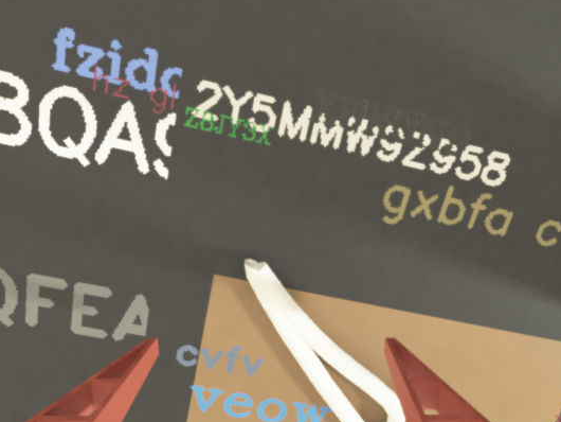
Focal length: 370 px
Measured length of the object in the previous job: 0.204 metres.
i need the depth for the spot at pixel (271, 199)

Roughly 0.123 metres.

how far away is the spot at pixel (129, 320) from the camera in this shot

Roughly 0.137 metres.

